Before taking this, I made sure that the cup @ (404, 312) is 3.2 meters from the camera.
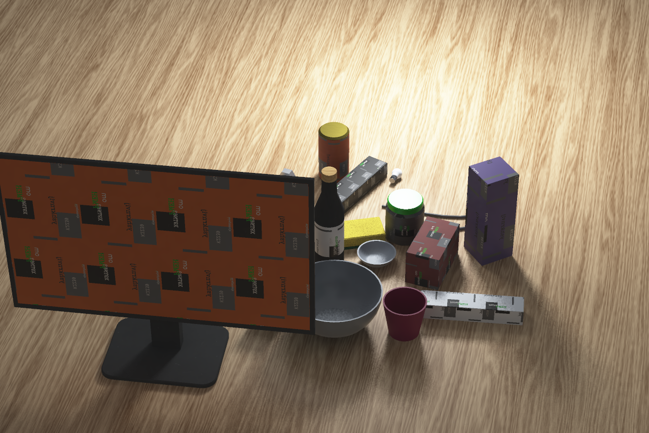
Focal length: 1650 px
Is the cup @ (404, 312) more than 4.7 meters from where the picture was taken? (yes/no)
no

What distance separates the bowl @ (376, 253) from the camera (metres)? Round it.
3.4 meters

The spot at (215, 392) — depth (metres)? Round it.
3.1 meters

